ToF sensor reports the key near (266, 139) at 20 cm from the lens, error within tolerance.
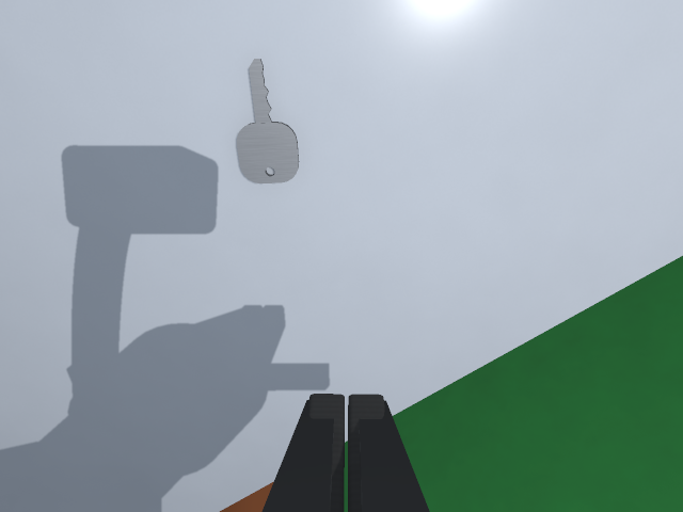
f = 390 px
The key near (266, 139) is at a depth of 20 cm.
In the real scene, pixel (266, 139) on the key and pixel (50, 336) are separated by 20 cm, point to point.
